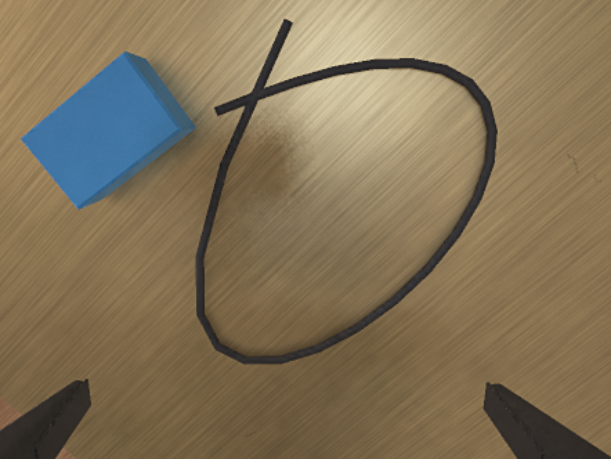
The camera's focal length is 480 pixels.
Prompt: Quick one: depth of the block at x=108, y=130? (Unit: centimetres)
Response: 17.2 centimetres

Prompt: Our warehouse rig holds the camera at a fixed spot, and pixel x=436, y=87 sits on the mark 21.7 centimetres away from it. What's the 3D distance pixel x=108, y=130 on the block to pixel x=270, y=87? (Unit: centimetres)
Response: 7.1 centimetres

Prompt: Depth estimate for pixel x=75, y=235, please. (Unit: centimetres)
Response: 22.8 centimetres

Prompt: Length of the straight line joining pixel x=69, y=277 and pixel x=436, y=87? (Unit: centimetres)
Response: 19.7 centimetres

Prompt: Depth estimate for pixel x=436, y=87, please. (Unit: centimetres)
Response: 21.7 centimetres

